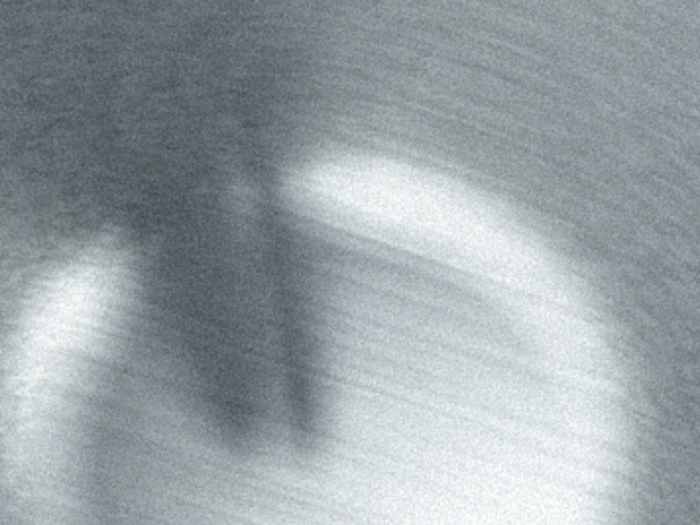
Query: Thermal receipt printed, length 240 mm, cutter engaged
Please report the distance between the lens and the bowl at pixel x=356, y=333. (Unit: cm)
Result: 13.9 cm.
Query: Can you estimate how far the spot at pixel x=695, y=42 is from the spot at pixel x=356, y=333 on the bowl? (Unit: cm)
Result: 5.9 cm.
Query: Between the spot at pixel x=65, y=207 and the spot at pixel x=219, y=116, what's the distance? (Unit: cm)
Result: 2.2 cm.
